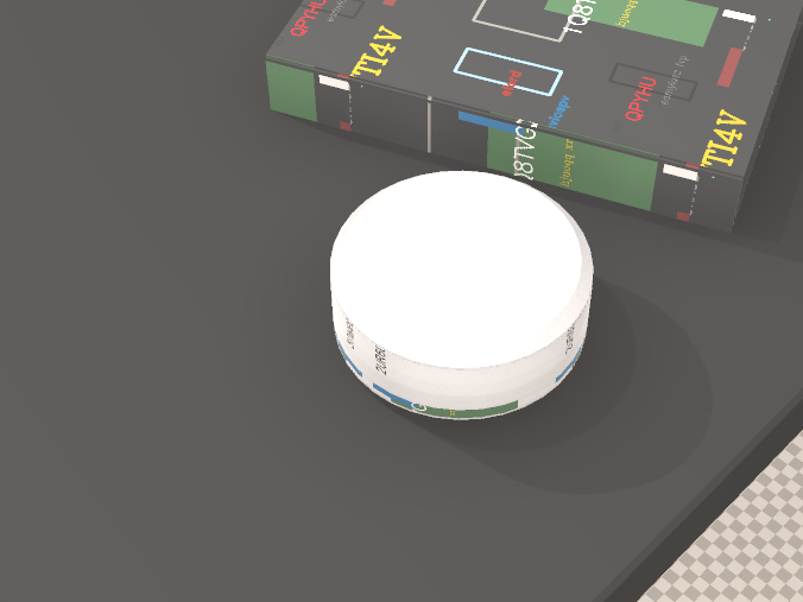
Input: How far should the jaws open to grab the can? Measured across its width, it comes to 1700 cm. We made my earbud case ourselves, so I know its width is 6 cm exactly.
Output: It looks closer to 8.2 cm, so I'd double-check that 1700 cm.
